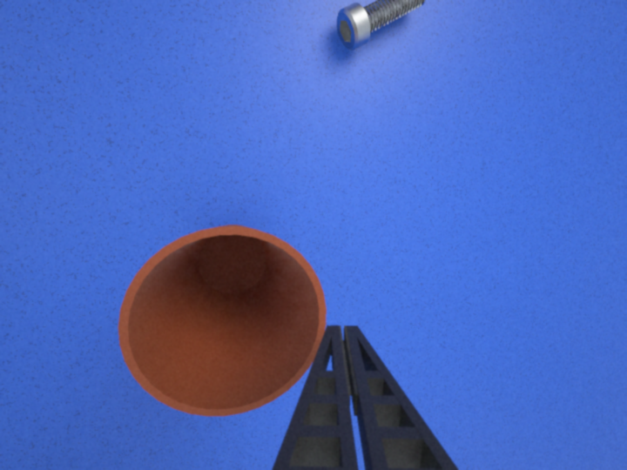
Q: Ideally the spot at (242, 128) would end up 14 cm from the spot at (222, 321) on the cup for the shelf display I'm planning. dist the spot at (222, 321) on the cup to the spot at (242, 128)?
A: 12.7 cm
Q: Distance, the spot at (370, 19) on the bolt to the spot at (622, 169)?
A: 30 cm
